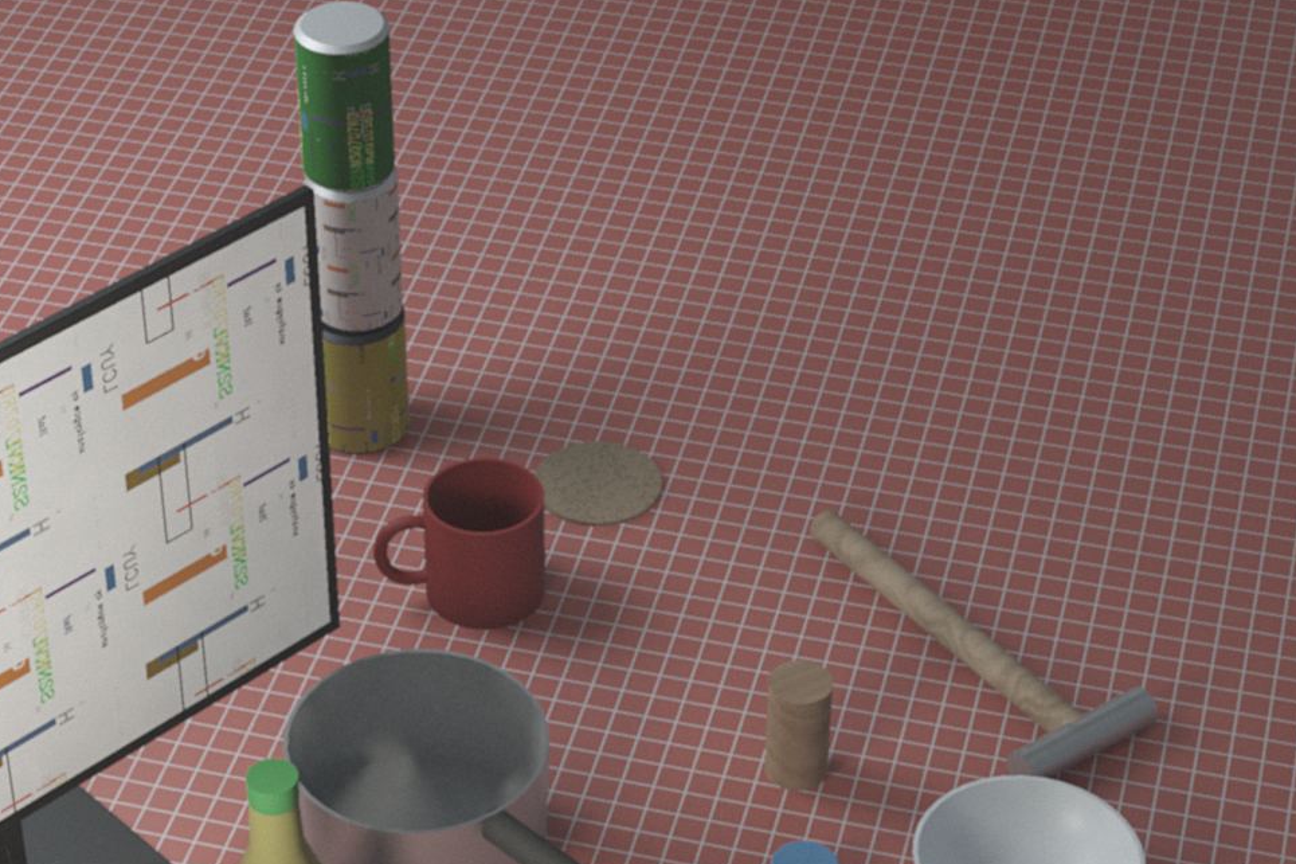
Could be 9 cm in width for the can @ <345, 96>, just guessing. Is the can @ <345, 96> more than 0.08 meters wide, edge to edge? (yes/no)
no

